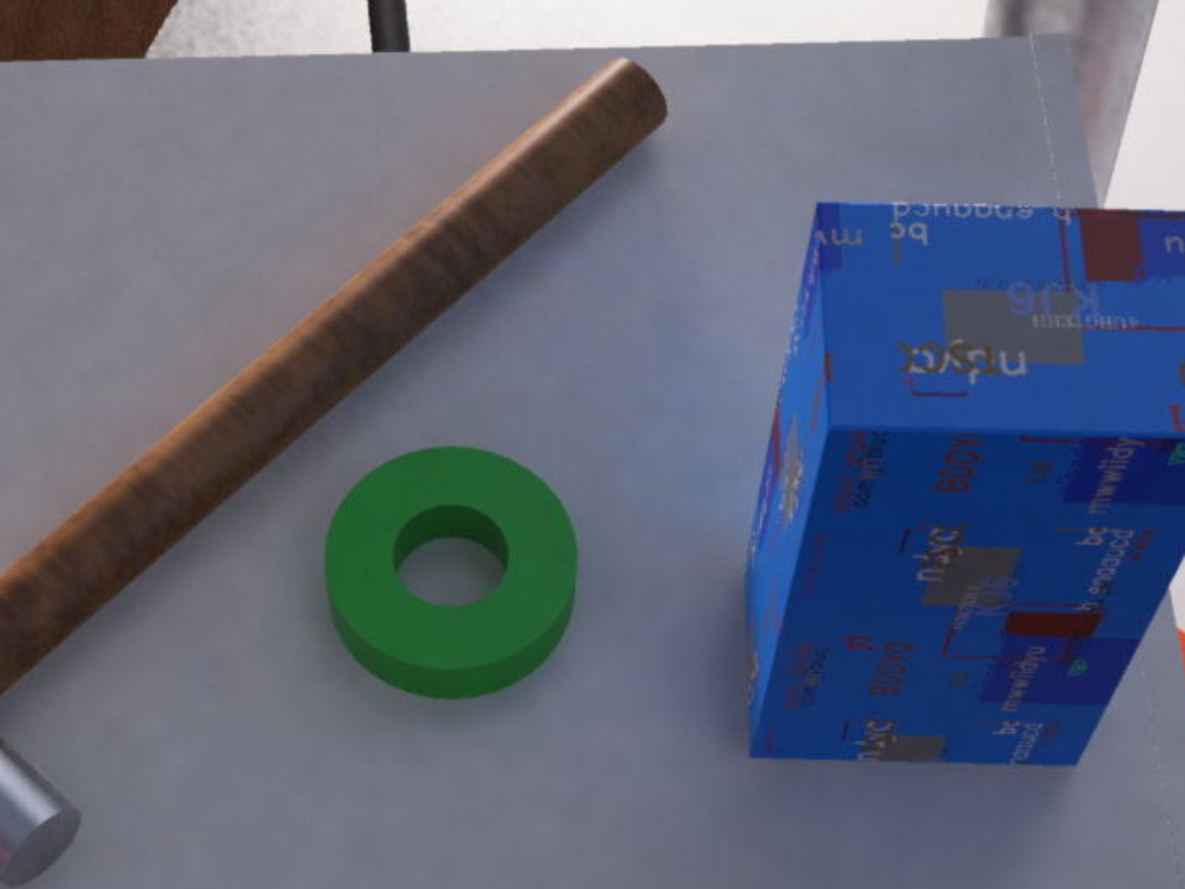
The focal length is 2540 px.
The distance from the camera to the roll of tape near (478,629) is 27.1 in.
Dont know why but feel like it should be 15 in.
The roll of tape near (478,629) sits 27.1 in from the camera.
